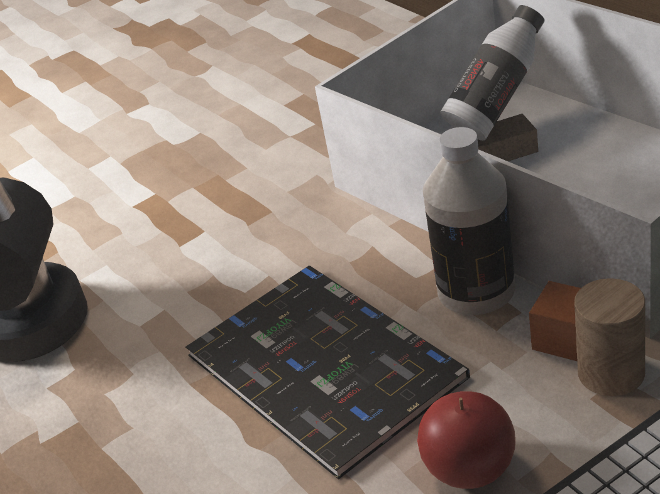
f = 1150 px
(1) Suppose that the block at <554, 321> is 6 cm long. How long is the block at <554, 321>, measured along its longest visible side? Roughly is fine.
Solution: 6 cm
